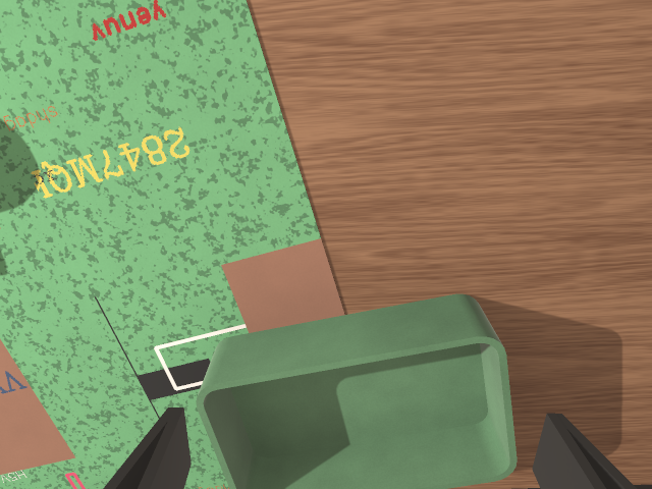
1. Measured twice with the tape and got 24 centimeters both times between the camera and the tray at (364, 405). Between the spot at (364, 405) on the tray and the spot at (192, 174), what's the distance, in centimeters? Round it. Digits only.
14
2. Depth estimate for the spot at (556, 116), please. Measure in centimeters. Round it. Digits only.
19
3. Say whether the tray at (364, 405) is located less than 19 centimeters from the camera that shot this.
no
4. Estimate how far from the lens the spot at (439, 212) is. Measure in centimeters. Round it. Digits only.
21
